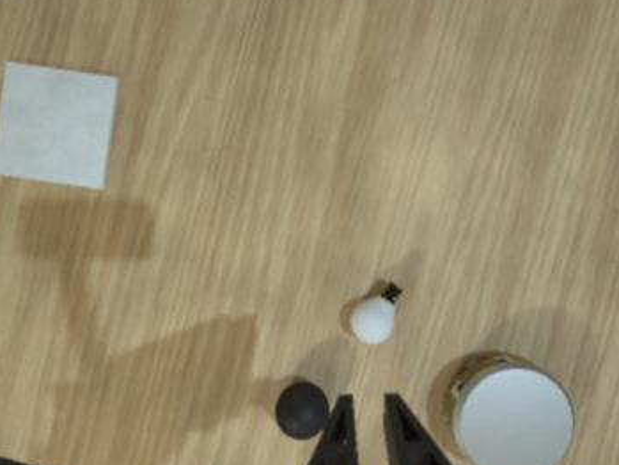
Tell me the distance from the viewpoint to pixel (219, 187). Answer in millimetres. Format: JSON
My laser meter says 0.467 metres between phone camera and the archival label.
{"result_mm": 309}

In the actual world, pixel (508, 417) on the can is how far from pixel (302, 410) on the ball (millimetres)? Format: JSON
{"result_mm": 141}

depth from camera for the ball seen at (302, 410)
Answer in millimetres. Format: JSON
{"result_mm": 255}

